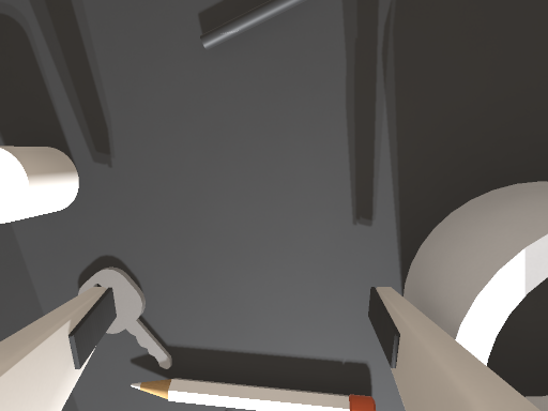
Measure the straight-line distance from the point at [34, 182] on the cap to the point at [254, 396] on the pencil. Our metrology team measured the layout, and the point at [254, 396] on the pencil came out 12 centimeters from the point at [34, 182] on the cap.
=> I get 12 centimeters.
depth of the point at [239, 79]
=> The camera is 13.8 centimeters from the point at [239, 79].
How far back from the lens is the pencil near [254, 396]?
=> Depth: 14.9 centimeters.
